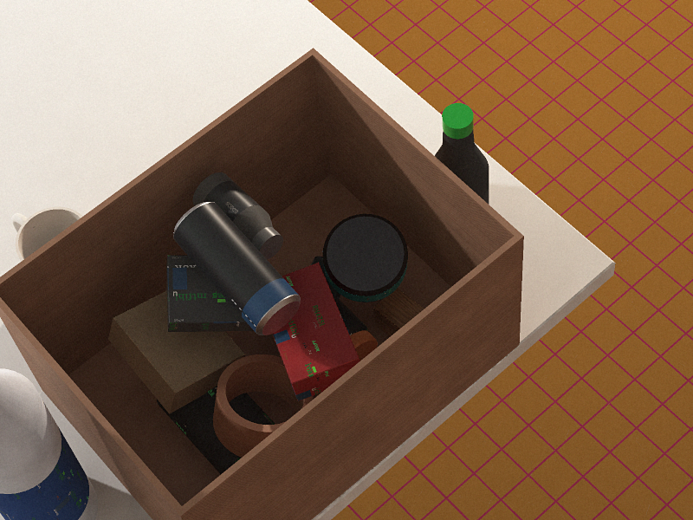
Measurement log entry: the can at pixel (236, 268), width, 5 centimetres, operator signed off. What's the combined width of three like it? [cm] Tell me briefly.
That comes to 15 centimetres.
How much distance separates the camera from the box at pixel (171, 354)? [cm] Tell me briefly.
145 centimetres.
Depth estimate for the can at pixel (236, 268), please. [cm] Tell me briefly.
The camera is 139 centimetres from the can at pixel (236, 268).
